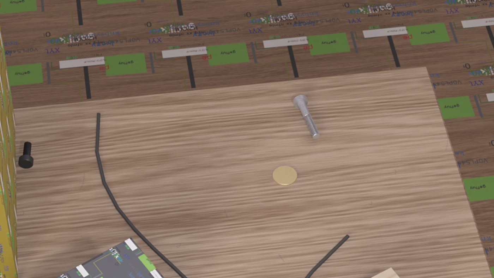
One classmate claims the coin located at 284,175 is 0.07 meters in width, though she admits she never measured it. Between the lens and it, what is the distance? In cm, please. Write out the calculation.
Real span: about 2.5 cm
Endpoints: (272, 175), (296, 175)
Span in the image = 296 - 272 = 24 px
Focal length: about 1520 px
Depth = focal length * real span / span in the image = 1520 * 2.5 / 24 = 158.3 cm
